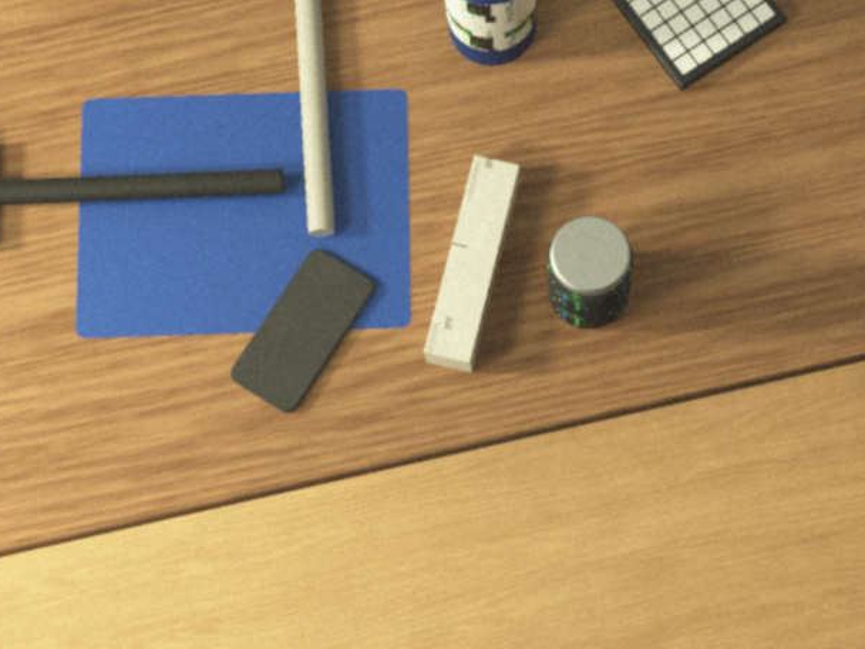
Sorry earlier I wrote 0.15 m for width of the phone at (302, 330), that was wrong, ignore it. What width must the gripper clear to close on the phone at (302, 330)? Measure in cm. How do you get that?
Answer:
Distance ~ 219.6 cm
Edges: (270, 309), (333, 350)
Apparent span = sqrt((333 - 270)**2 + (350 - 309)**2) = 75 px
Focal length ~ 2300 px
Real span = distance * apparent span / focal length = 219.6 * 75 / 2300 = 7.2 cm
